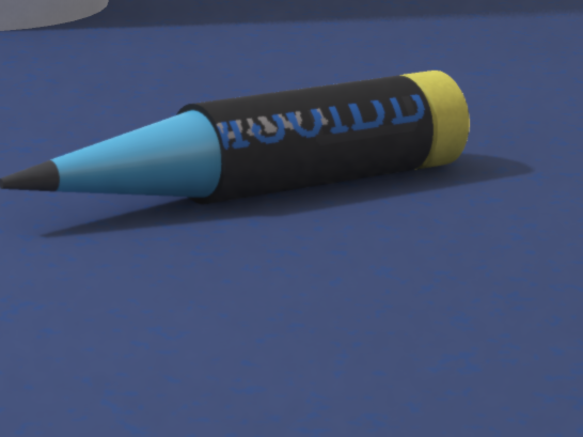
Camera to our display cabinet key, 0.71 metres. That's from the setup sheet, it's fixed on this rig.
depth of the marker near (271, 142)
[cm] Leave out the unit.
38.8
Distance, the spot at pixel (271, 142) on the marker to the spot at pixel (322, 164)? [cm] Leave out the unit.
1.2
